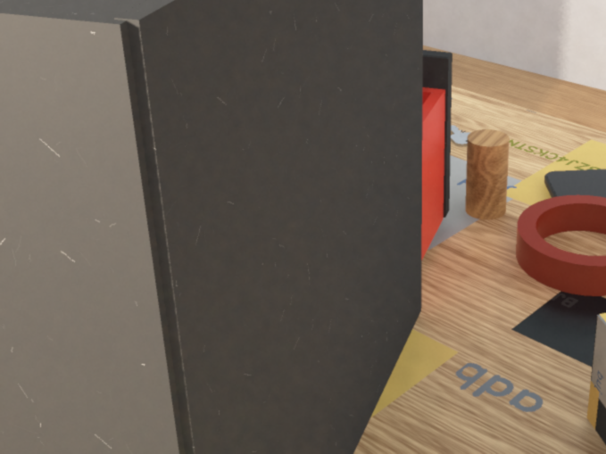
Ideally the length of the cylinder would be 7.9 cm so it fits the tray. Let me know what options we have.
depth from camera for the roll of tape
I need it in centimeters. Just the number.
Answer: 64.7
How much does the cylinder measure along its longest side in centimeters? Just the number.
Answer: 6.9
